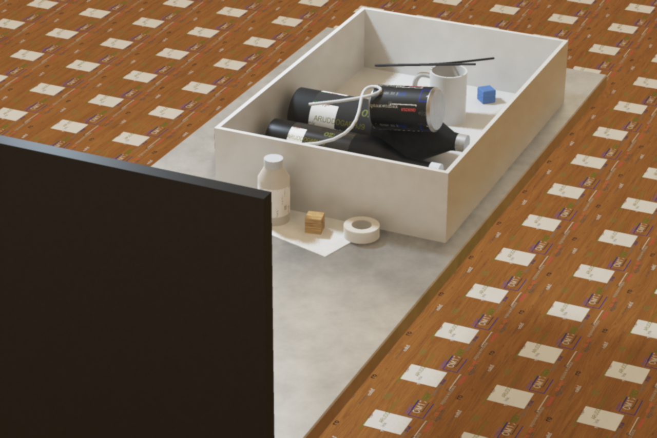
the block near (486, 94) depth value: 328 centimetres
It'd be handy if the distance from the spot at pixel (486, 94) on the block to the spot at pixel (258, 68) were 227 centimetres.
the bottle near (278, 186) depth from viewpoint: 283 centimetres
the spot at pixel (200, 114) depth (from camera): 518 centimetres
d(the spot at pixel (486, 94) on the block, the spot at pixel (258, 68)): 228 centimetres
